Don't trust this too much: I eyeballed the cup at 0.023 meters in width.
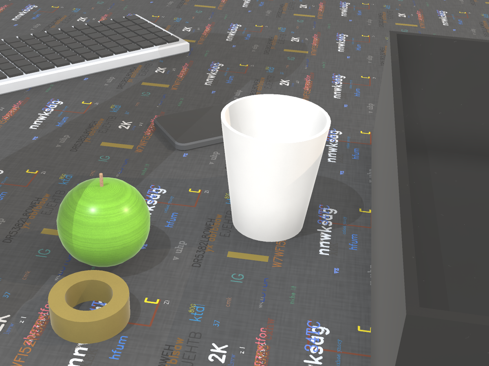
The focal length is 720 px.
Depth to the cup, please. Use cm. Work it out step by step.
True size: about 7.3 cm
Endpoints: (226, 172), (320, 162)
Apparent size = sqrt((320 - 226)^2 + (172 - 162)^2) = 95 px
Depth = focal length * true size / apparent size = 720 * 7.3 / 95 = 55.3 cm
